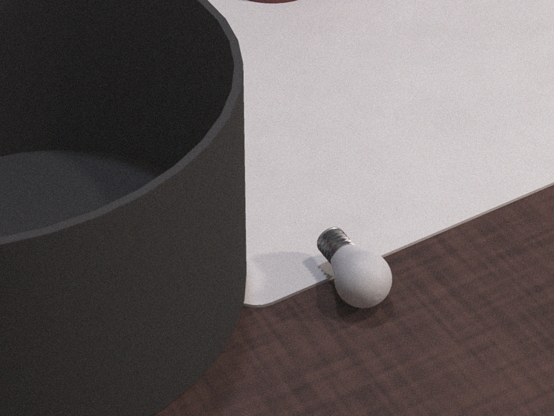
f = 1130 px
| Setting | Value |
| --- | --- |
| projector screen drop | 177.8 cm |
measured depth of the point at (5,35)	45.2 cm
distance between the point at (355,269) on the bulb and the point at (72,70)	14.8 cm
